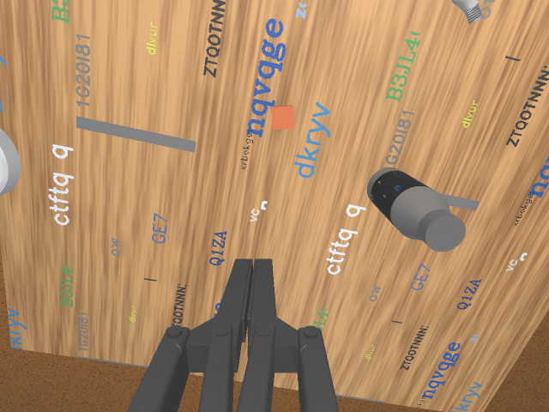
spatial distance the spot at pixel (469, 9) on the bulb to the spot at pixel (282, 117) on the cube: 188 mm
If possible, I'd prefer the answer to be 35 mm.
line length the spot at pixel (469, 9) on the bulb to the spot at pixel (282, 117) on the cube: 188 mm
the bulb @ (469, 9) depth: 269 mm
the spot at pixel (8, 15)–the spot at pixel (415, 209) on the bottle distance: 401 mm
